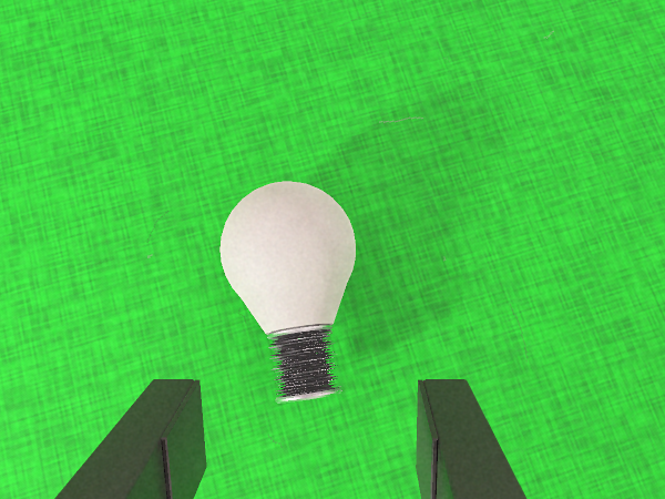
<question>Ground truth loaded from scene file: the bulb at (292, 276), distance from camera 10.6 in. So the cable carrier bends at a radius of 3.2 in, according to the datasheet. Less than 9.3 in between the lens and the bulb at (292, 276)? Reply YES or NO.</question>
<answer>NO</answer>
